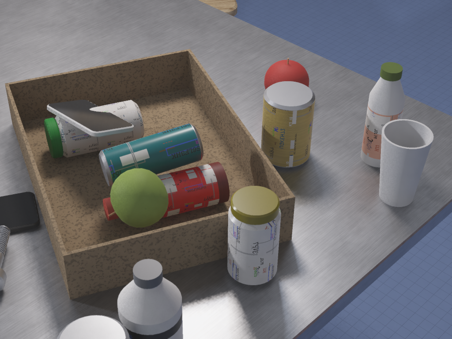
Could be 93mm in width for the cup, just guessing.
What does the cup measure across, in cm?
Approximately 5.8 centimeters
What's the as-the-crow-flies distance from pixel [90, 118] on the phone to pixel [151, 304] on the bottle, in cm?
Approximately 41.3 centimeters
